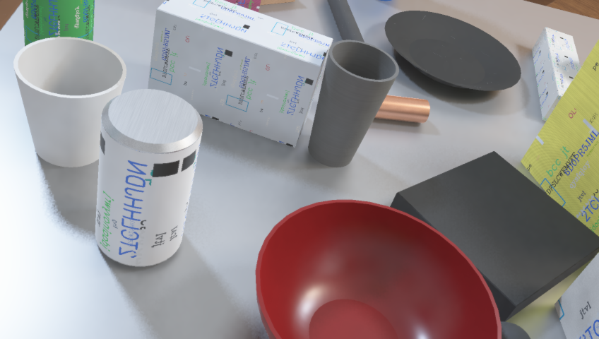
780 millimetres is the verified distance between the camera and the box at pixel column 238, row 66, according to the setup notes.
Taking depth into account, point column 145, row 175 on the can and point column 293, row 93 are 291 millimetres apart.
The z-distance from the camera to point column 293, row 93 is 786 millimetres.
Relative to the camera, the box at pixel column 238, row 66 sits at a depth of 780 millimetres.
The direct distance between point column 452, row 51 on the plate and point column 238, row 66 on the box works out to 530 millimetres.
